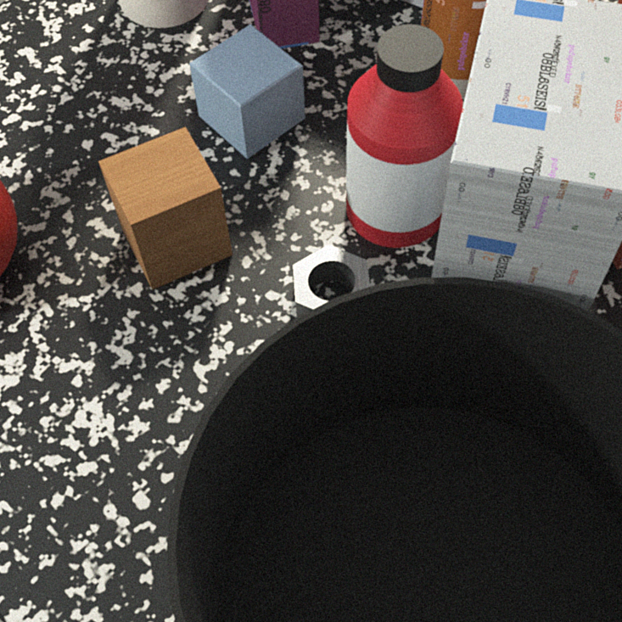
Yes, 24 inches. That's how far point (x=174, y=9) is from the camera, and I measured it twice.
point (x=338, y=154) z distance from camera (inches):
22
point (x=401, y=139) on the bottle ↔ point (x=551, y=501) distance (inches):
7
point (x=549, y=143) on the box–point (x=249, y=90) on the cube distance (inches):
9
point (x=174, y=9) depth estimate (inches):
24
